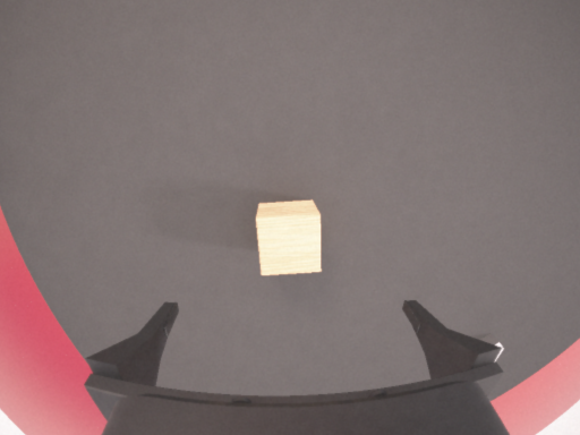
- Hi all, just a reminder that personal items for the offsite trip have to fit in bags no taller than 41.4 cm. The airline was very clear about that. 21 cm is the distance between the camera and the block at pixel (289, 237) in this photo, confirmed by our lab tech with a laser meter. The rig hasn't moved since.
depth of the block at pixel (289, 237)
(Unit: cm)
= 21
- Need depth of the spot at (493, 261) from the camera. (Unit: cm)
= 28.3
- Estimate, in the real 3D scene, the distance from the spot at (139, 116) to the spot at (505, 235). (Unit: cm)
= 40.7
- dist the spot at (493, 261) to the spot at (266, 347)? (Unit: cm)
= 28.4
